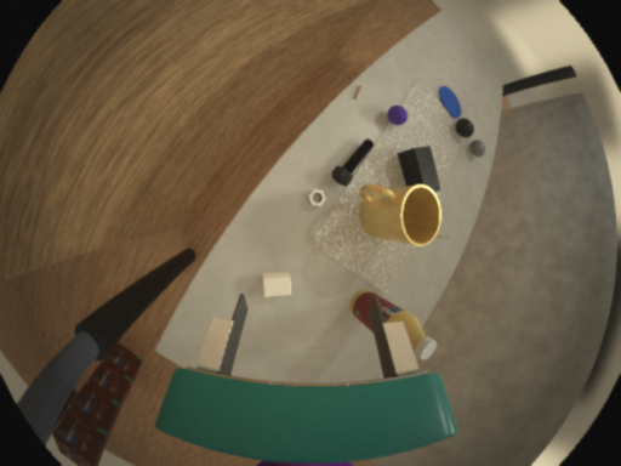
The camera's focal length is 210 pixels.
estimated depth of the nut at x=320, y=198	344 millimetres
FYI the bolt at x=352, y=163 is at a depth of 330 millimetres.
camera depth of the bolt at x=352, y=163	330 millimetres
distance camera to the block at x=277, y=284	308 millimetres
